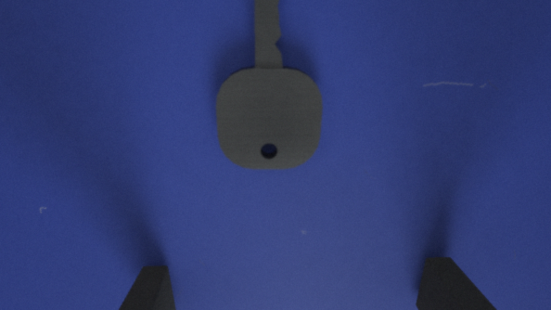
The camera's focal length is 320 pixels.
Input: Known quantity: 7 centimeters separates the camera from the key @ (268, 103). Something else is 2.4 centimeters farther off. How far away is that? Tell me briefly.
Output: That comes to 9.4 centimeters.
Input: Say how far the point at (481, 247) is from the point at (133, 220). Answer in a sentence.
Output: A straight line from the point at (481, 247) to the point at (133, 220) would be 9.8 centimeters long.
